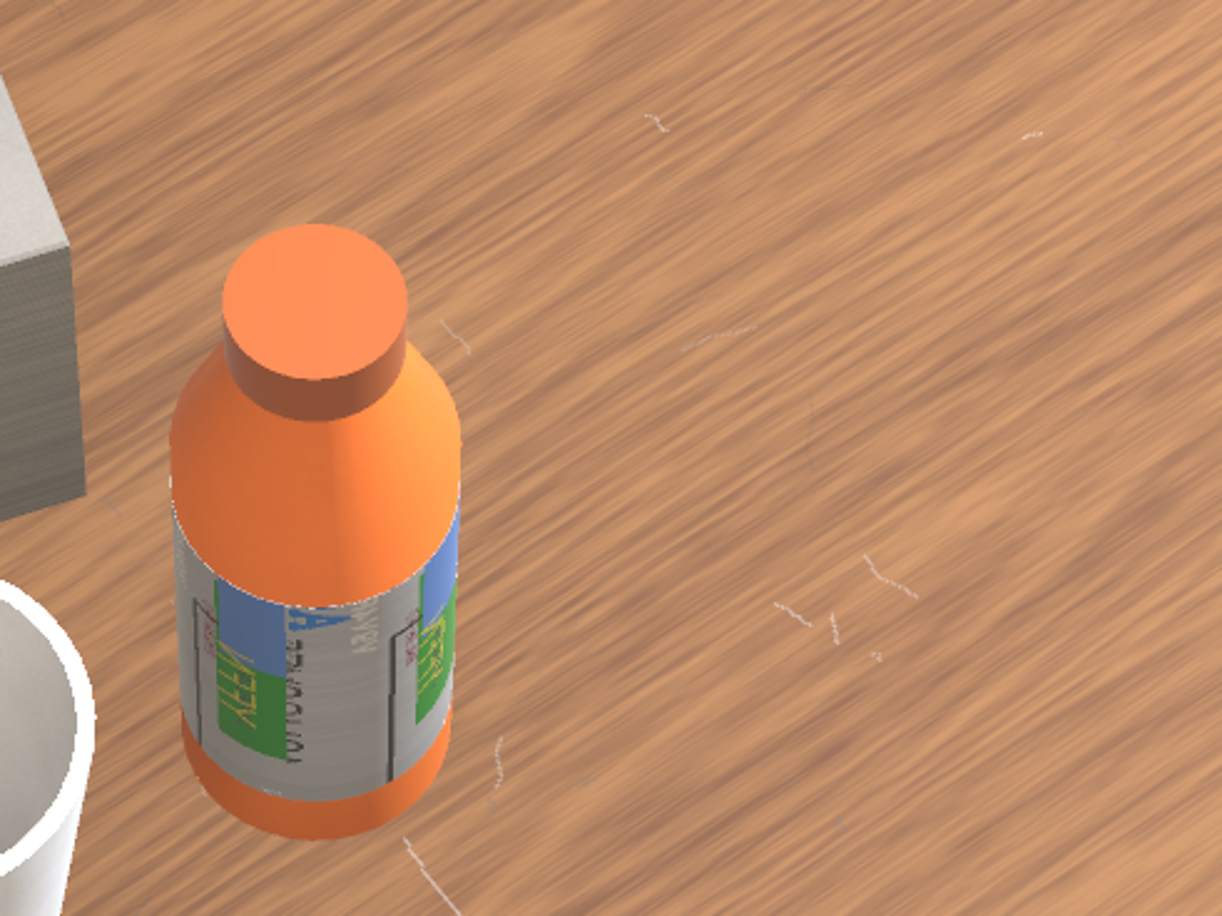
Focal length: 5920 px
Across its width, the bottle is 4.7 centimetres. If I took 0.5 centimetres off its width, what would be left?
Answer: 4.2 centimetres.
